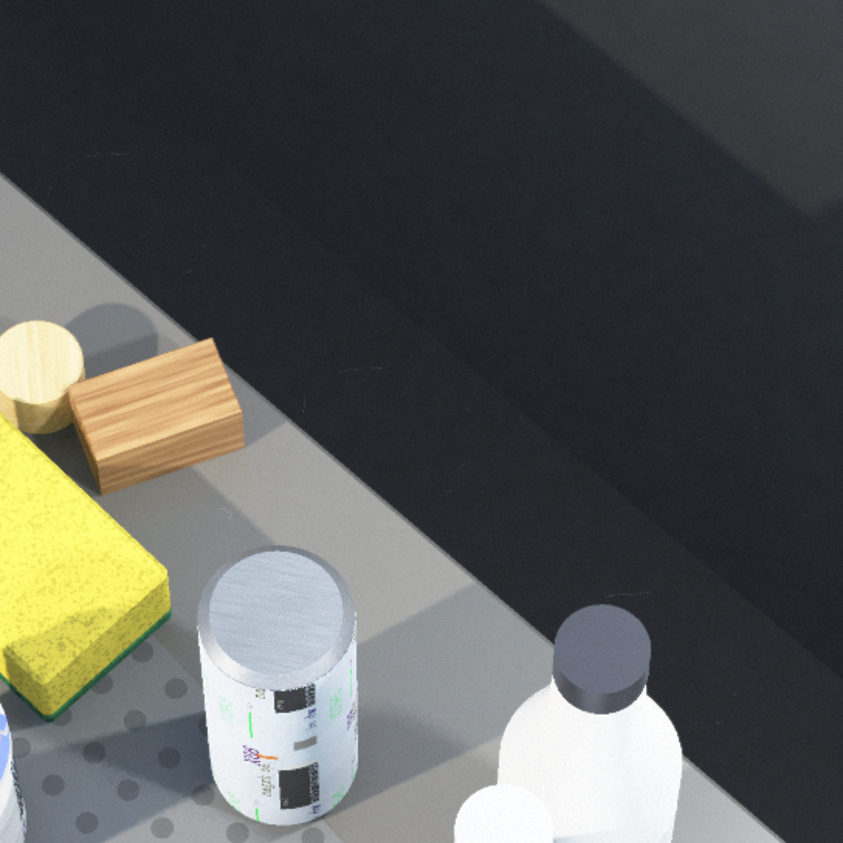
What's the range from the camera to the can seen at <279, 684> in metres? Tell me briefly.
Looks like 1.53 m.
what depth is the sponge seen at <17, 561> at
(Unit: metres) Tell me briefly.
1.65 m.
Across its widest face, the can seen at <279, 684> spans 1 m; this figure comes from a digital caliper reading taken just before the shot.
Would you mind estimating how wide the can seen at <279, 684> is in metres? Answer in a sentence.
I think there's been a mix-up: it looks like 0.05 m, not 1 m.
